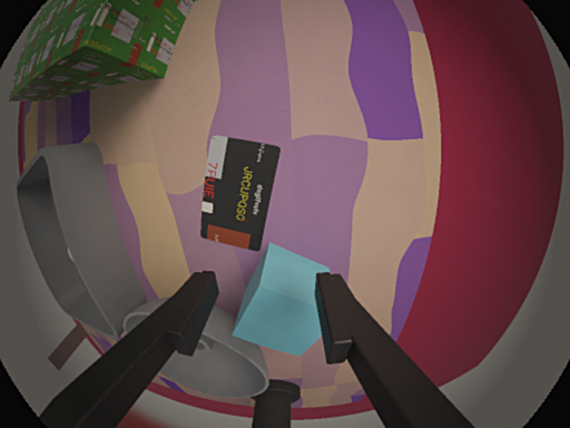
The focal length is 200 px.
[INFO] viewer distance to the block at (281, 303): 11cm
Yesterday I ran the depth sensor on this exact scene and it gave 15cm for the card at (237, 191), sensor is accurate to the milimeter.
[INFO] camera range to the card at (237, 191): 15cm
